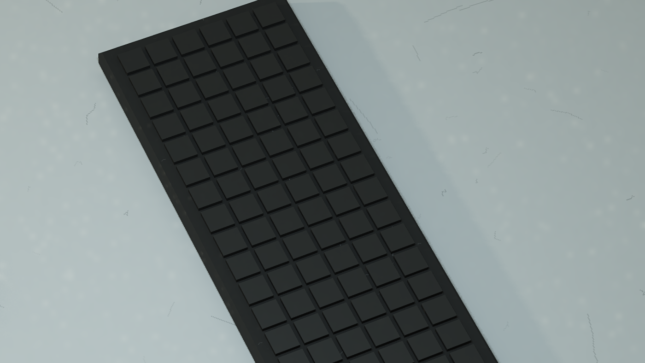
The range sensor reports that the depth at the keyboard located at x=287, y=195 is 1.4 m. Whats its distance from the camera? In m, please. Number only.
1.4
